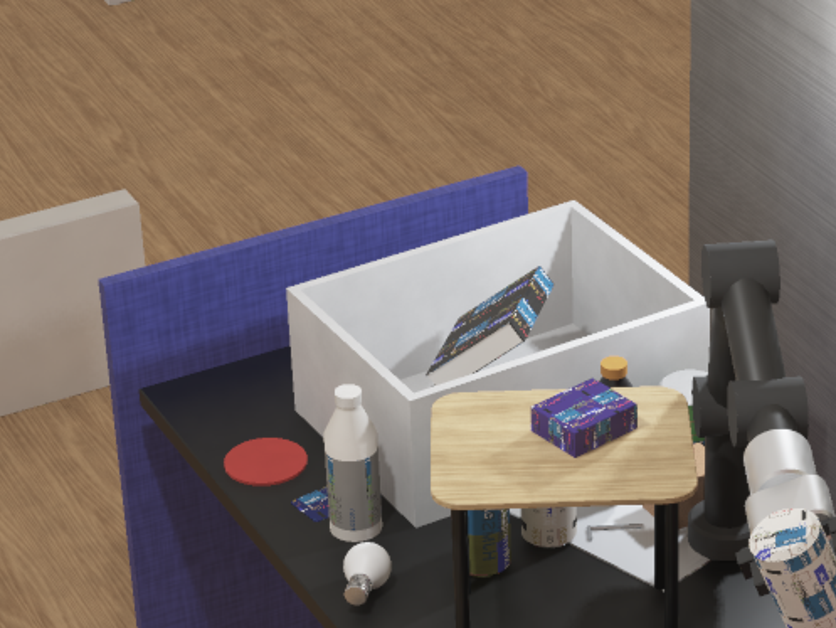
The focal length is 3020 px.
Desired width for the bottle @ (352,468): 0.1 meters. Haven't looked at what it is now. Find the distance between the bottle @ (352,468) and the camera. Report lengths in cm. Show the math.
Physical size ≈ 5.6 cm
Opposite edges: (327, 464), (377, 461)
Size in the image = √((377 - 327)² + (464 - 461)²) = 50 px
Distance from the camera = focal length × physical size / size in the image = 3020 × 5.6 / 50 = 338.2 cm
